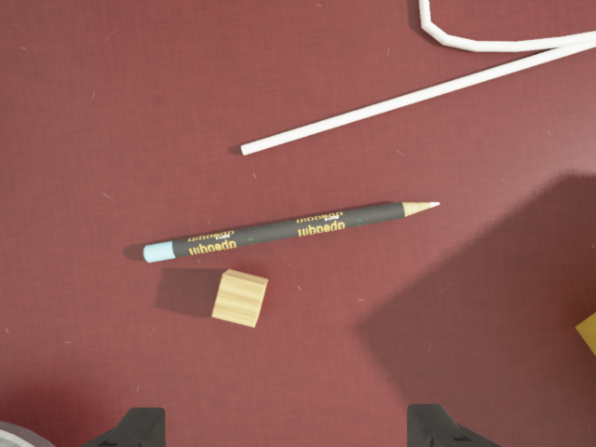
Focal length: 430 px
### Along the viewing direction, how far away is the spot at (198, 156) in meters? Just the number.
0.221

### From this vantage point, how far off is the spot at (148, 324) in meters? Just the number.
0.222

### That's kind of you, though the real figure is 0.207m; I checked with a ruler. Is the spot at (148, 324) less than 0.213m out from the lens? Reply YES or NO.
YES.

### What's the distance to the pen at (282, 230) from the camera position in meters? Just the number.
0.198

